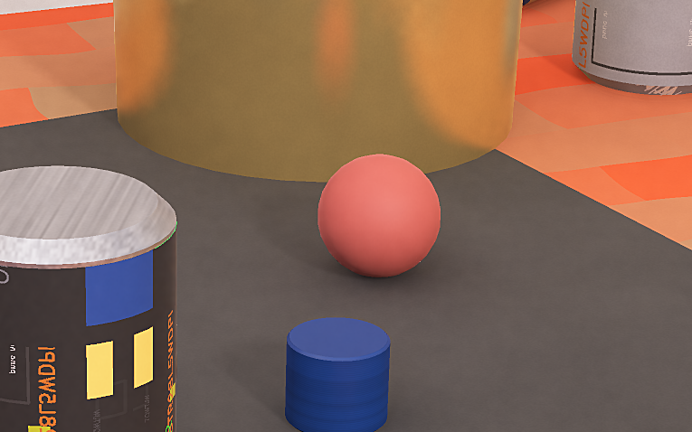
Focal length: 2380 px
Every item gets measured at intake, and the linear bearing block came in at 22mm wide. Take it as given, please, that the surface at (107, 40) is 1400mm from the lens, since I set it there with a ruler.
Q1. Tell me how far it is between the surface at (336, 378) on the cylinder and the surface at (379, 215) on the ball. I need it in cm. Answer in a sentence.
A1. It comes to 14.6 centimetres.

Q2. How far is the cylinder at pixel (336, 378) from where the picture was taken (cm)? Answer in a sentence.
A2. That's 90.8 centimetres.

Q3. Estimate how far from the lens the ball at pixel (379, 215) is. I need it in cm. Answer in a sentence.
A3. That's 103.8 centimetres.

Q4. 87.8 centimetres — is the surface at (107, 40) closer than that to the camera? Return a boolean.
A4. False

